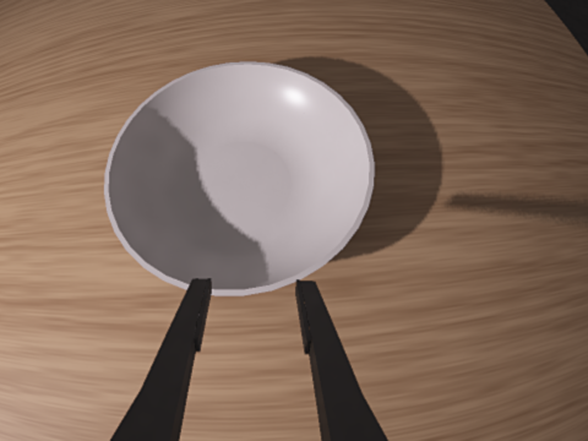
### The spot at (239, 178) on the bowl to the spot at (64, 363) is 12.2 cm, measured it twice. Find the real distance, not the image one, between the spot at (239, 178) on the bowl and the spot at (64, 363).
12.2 cm.

